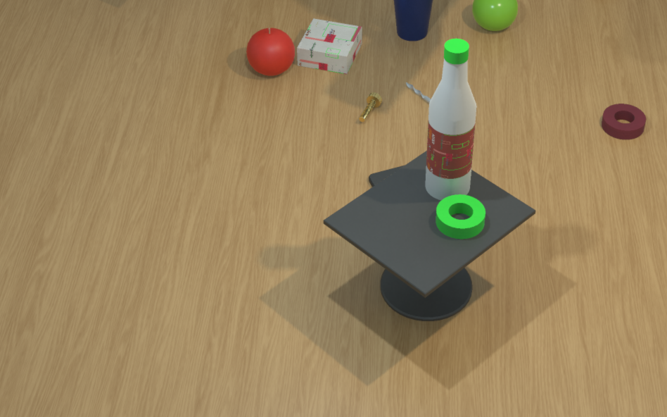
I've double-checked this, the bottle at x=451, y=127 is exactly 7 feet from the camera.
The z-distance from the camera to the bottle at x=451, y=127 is 7 feet.
